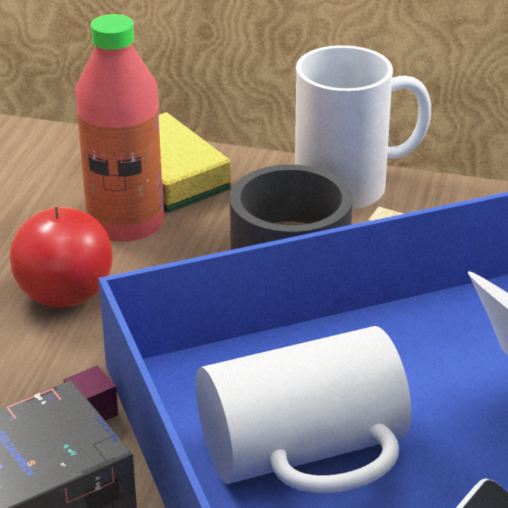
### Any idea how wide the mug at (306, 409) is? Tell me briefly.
Around 5 inches across.

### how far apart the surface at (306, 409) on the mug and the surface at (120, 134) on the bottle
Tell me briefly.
Estimated: 11.5 inches.

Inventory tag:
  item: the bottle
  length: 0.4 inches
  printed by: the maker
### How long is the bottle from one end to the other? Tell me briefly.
That 0.4 inches doesn't fit this picture. I'd estimate 6.9 inches.

